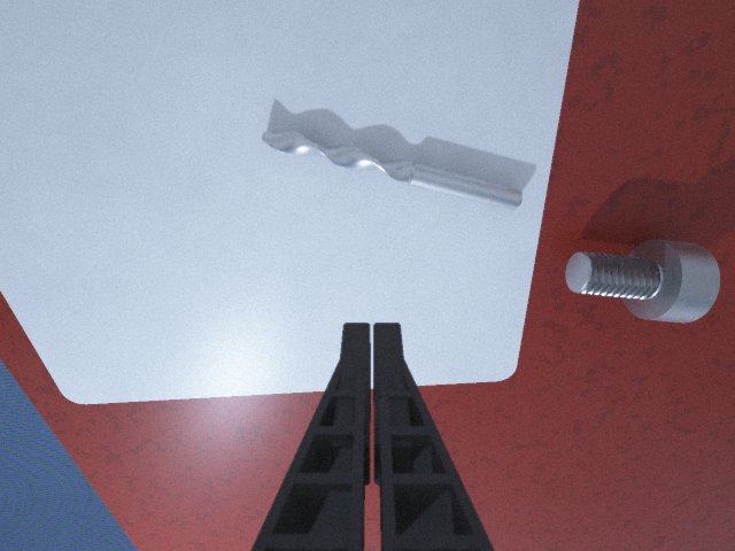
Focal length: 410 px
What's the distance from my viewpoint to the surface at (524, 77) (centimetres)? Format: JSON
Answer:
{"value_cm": 16.7}
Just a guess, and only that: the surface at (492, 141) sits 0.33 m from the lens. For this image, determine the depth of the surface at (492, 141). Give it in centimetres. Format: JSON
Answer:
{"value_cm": 18}
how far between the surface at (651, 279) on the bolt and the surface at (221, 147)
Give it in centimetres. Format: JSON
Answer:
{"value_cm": 19.9}
